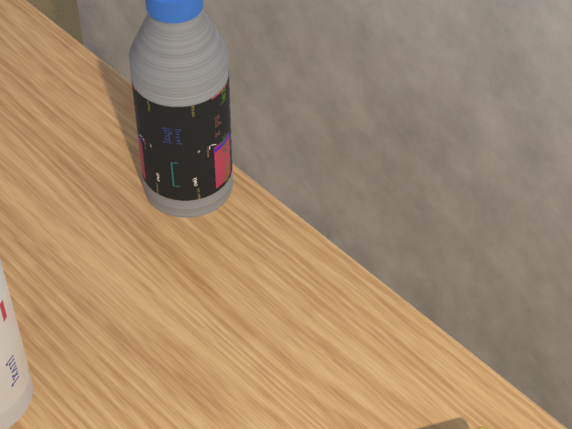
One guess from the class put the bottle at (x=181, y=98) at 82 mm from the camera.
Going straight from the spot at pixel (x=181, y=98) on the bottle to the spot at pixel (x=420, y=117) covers 461 mm.
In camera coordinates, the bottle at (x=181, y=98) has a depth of 664 mm.
